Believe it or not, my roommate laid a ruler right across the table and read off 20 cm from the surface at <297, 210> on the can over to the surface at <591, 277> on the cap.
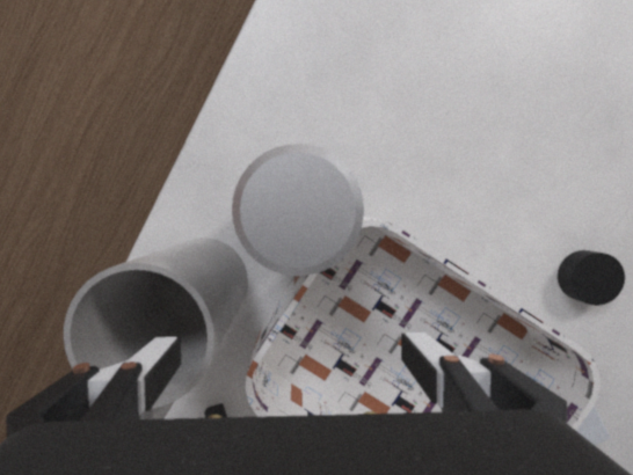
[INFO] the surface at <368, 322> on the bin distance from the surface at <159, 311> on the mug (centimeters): 12
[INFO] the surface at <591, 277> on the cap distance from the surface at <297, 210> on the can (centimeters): 20
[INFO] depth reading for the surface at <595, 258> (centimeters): 21
